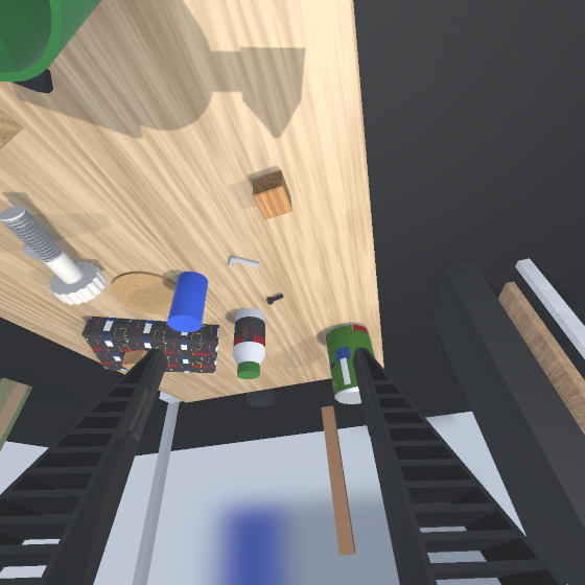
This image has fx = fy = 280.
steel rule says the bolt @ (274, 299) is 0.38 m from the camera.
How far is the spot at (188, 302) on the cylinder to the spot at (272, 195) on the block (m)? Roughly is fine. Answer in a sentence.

As the crow flies, the spot at (188, 302) on the cylinder to the spot at (272, 195) on the block is 0.15 m.

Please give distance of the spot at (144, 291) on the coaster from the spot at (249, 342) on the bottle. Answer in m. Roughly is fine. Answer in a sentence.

The vector from the spot at (144, 291) on the coaster to the spot at (249, 342) on the bottle has a length of 0.15 m.

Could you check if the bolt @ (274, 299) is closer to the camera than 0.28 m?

no

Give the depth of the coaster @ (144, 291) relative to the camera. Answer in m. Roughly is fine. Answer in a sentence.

The coaster @ (144, 291) has a depth from the camera of 0.35 m.

